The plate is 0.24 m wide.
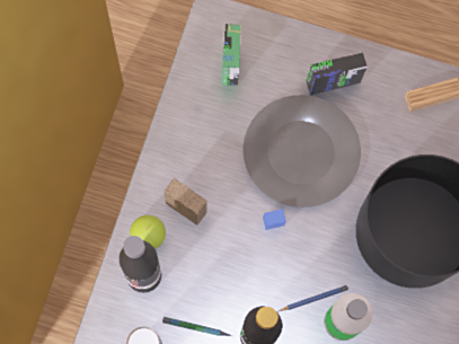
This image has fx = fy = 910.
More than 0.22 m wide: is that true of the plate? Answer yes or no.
Yes.

